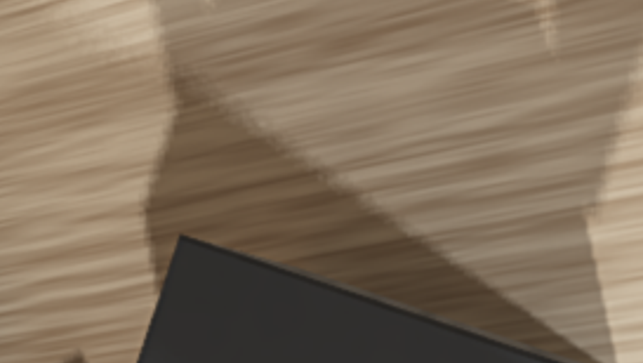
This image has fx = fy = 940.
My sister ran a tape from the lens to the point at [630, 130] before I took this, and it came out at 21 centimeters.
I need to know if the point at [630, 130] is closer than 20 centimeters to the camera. No.
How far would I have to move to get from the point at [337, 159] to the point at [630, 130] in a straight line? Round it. Around 7 centimeters.
